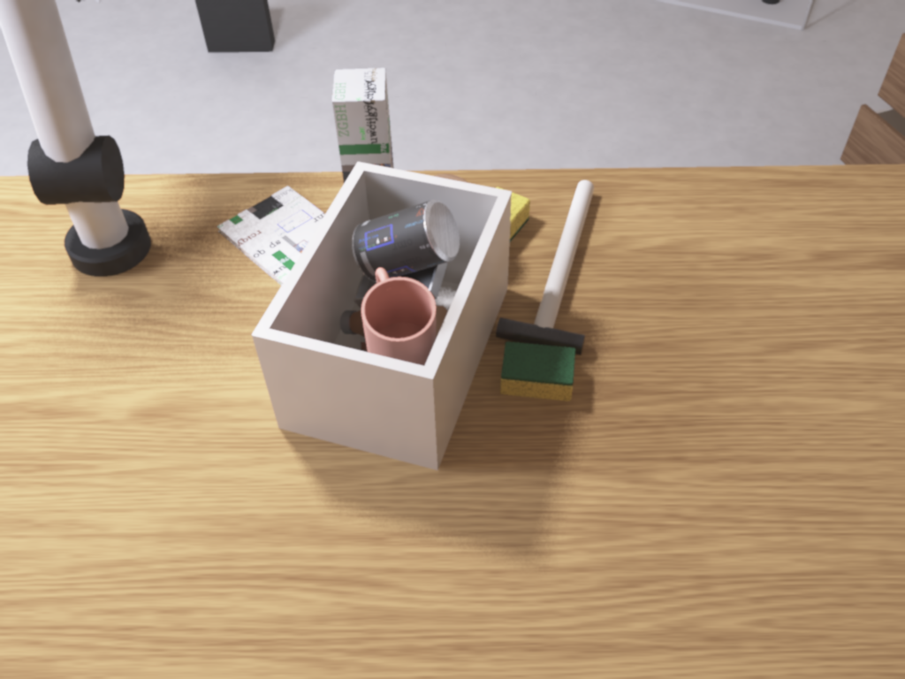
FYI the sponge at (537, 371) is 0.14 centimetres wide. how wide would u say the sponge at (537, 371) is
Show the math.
0.14 centimetres can't be right, so I'll go by the picture.
Depth ≈ 105.7 cm
Edges: (502, 367), (573, 374)
Size in the image = √((573 − 502)² + (374 − 367)²) = 71 px
Focal length ≈ 880 px
True size = depth × size in the image ÷ focal length = 105.7 × 71 ÷ 880 = 8.5 cm
